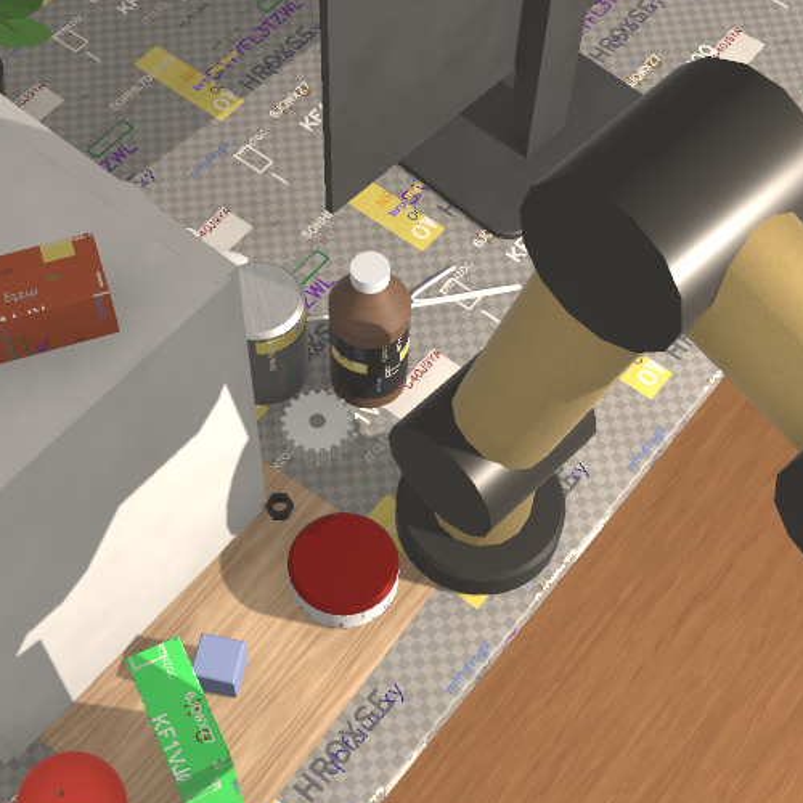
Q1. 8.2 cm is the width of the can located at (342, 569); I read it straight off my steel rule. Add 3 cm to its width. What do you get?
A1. 11.2 cm.

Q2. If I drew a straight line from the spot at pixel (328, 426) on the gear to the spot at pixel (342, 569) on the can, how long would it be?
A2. About 13.2 cm.

